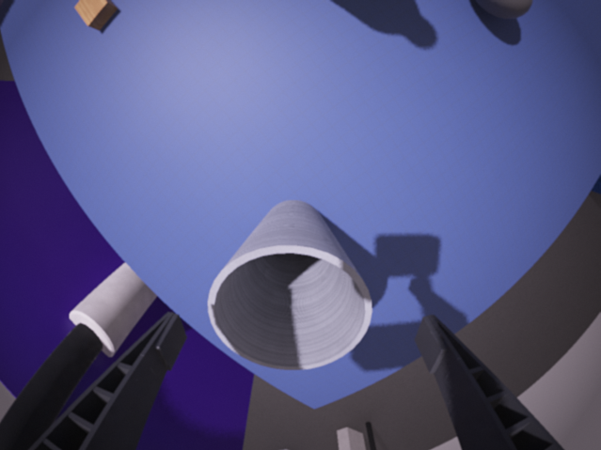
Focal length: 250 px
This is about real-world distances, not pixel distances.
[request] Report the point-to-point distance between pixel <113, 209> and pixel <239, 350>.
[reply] Roughly 0.2m
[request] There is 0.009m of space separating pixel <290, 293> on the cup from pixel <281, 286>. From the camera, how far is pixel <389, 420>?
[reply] Roughly 1.675m
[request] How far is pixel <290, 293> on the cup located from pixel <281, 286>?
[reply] 0.009m
